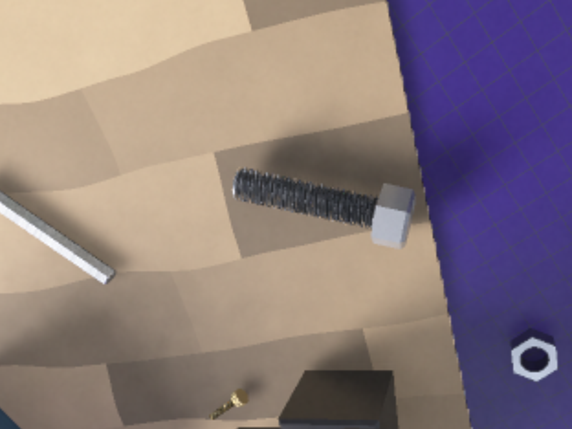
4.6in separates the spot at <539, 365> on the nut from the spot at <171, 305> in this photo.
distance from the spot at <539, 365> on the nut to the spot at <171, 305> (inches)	4.6
